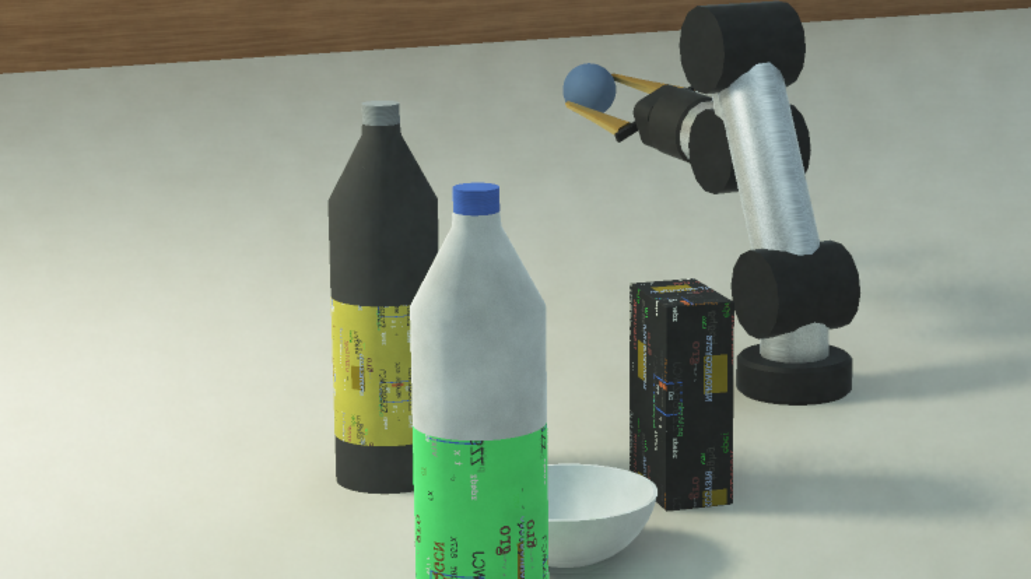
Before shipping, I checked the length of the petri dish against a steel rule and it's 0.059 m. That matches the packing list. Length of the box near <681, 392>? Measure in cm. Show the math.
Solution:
Depth ≈ 182.6 cm
Endpoints: (681, 280), (681, 509)
Size in the image = 509 − 280 = 229 px
Focal length ≈ 2310 px
Real size = depth × size in the image ÷ focal length = 182.6 × 229 ÷ 2310 = 18.1 cm
